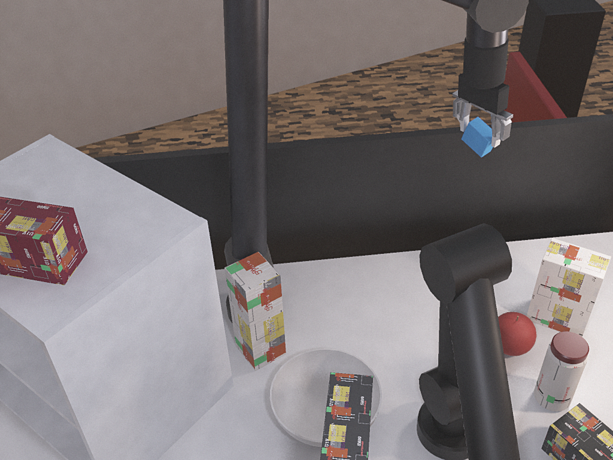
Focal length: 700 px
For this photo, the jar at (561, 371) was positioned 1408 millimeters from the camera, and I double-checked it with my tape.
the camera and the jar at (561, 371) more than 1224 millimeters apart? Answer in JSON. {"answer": true}
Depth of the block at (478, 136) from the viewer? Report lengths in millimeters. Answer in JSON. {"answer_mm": 1515}
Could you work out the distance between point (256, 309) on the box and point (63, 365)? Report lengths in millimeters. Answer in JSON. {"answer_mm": 471}
